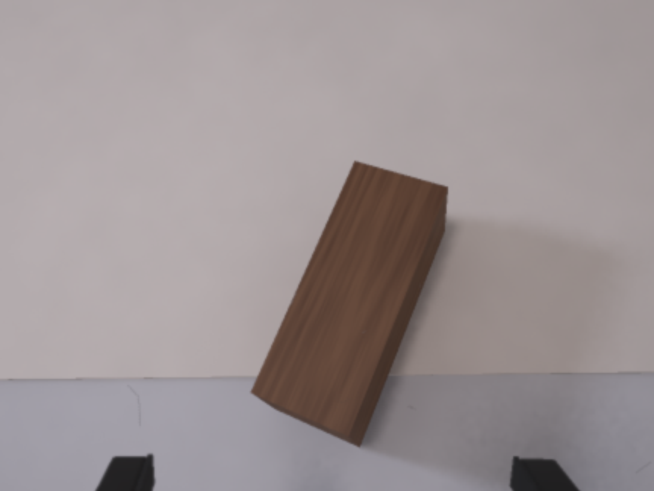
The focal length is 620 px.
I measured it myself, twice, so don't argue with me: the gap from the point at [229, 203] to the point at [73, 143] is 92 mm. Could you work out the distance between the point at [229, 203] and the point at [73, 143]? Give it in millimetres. 92
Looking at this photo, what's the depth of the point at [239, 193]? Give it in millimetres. 273
